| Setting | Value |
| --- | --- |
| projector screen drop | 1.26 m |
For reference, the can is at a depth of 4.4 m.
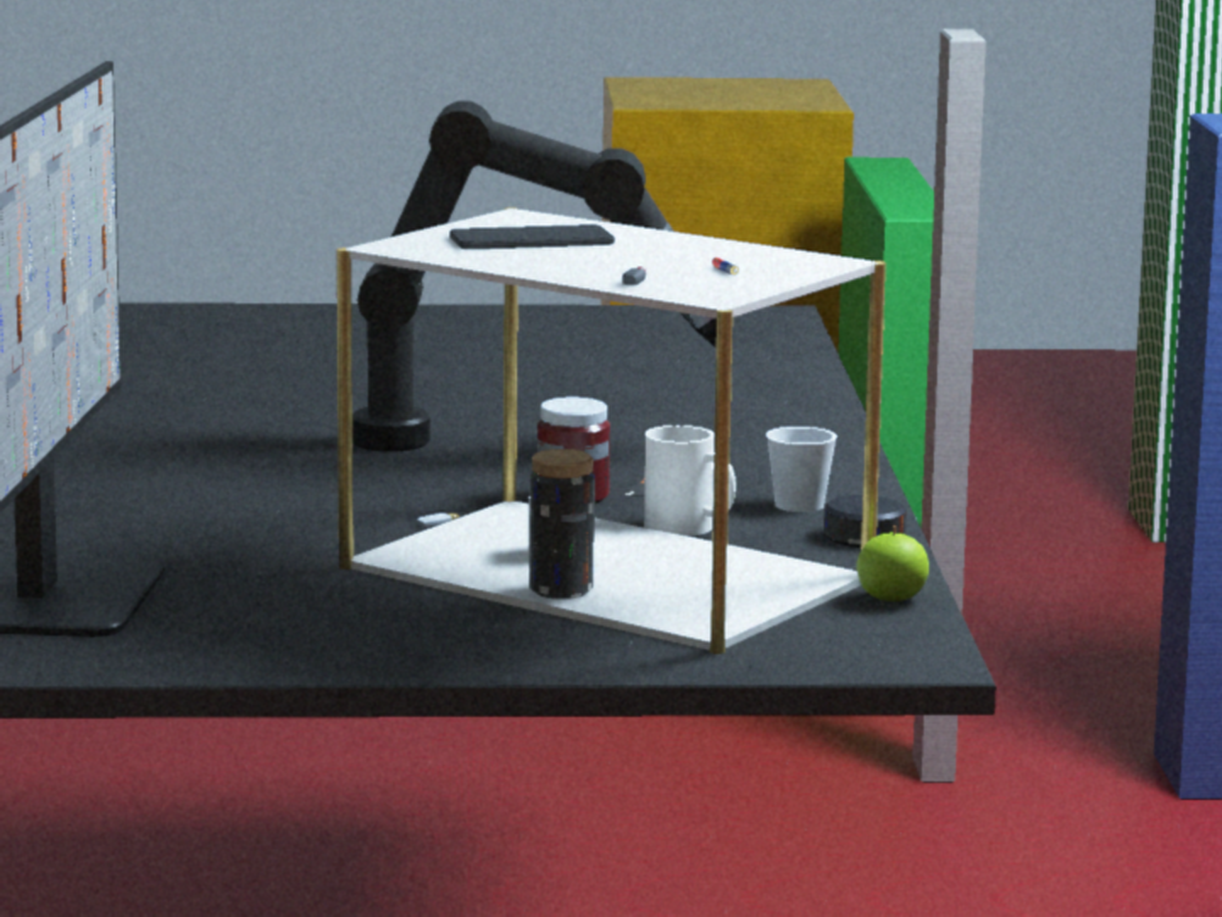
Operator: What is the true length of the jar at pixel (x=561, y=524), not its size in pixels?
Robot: Roughly 0.19 m
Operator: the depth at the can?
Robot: 4.4 m
